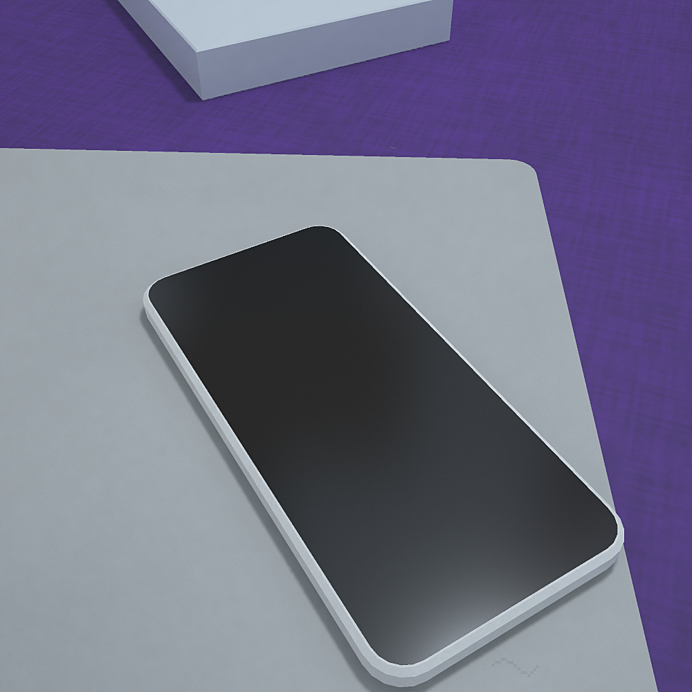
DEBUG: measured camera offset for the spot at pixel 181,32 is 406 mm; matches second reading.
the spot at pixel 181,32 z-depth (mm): 406
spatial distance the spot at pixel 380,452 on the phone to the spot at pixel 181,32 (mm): 269
